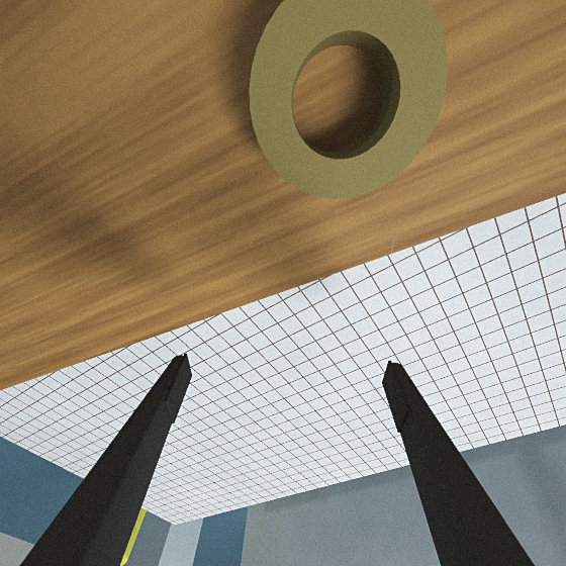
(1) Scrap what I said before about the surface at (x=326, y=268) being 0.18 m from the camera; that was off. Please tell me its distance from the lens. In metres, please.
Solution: 0.134 m
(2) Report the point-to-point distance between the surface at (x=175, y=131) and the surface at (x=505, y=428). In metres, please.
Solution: 0.266 m
